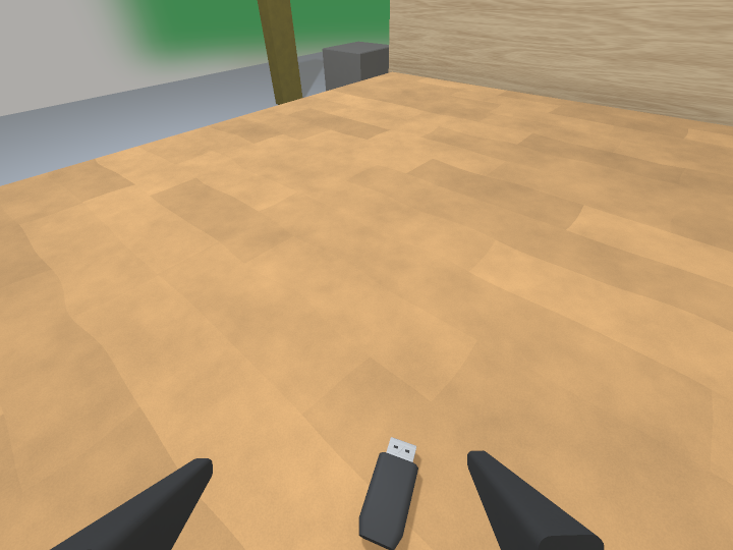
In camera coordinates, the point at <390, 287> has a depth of 11 inches.
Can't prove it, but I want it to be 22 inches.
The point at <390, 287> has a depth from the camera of 11 inches.
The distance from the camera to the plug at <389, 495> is 6 inches.
